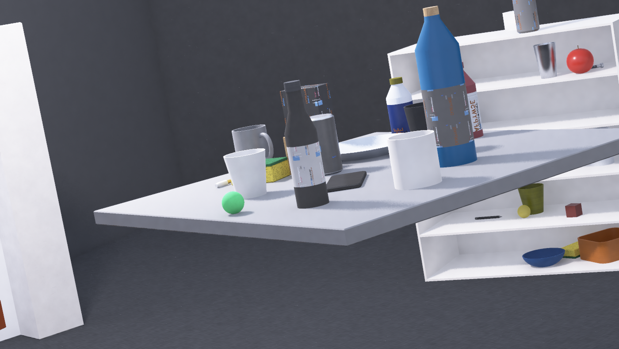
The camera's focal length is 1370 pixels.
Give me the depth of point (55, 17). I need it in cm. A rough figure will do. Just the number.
613
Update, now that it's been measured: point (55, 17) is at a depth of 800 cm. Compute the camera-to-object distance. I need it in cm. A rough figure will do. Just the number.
800
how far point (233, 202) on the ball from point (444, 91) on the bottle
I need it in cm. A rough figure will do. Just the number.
61
